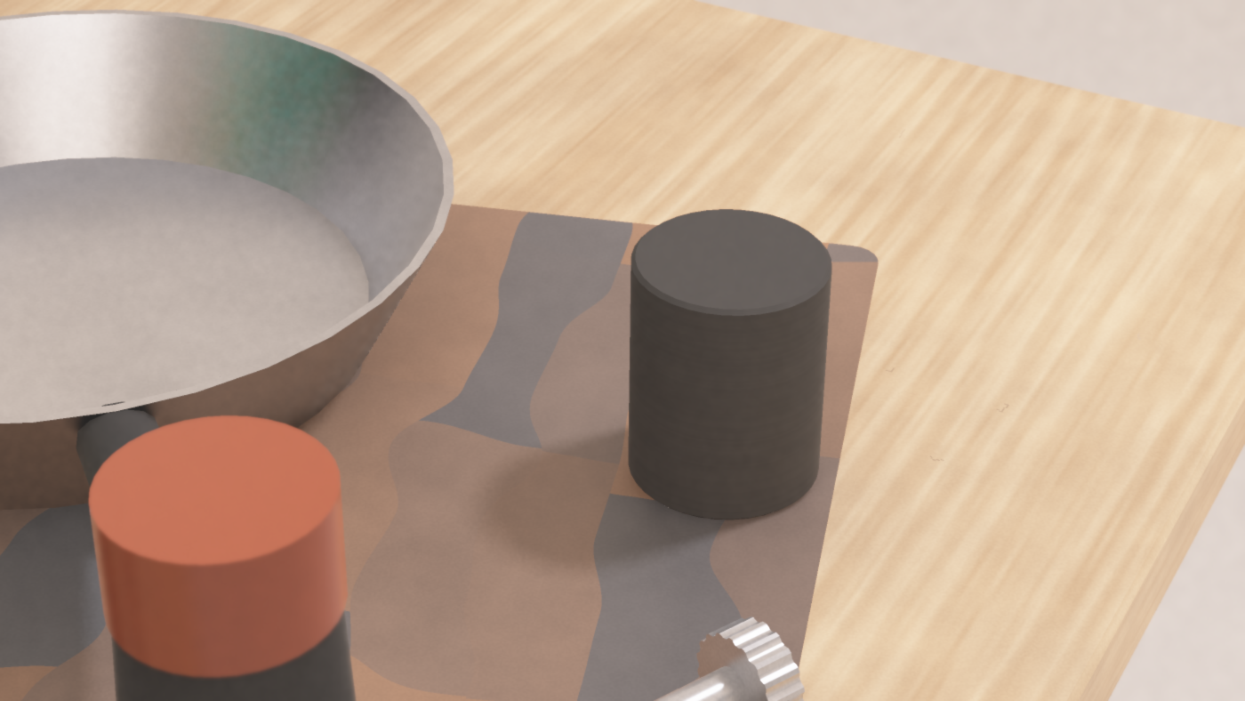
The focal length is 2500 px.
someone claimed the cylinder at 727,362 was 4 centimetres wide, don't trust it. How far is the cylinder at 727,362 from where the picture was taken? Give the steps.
Physical span ≈ 5.2 cm
Edge pixels: (630, 362), (825, 365)
Apparent span = √((825 - 630)² + (365 - 362)²) = 195 px
Distance from the camera = focal length × physical span / apparent span = 2500 × 5.2 / 195 = 66.7 cm
